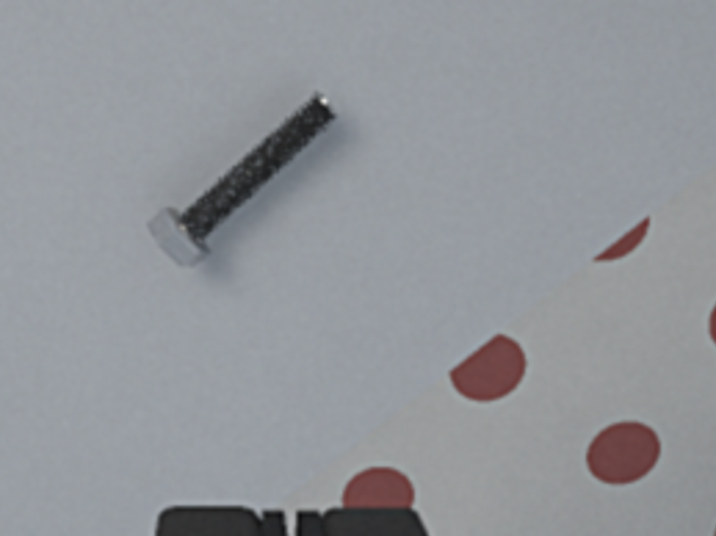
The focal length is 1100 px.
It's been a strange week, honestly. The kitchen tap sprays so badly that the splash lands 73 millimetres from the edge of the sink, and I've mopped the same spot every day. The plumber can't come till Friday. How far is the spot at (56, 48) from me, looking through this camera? 219 millimetres
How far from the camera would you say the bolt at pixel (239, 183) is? 226 millimetres
